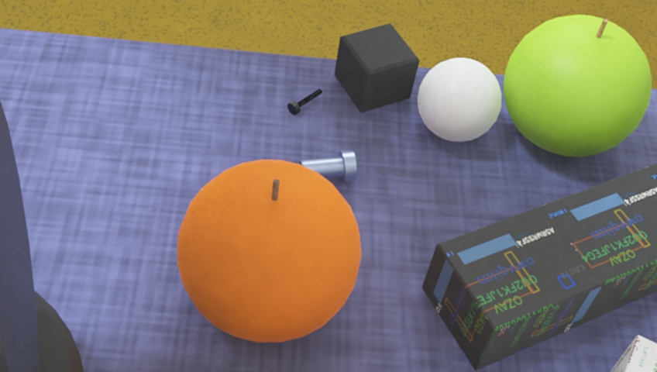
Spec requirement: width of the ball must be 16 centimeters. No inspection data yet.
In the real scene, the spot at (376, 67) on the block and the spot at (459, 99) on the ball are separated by 5 centimeters, point to point.
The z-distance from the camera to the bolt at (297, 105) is 46 centimeters.
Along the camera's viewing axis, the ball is 44 centimeters out.
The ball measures 4 centimeters across.
